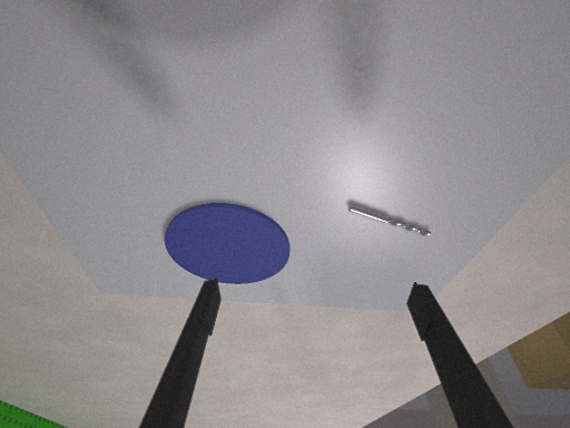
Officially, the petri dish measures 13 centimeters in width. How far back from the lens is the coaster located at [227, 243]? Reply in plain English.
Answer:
The z-distance from the camera to the coaster located at [227, 243] is 20.7 centimeters.
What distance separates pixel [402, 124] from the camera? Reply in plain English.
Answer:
The camera is separated from pixel [402, 124] by 14.4 centimeters.
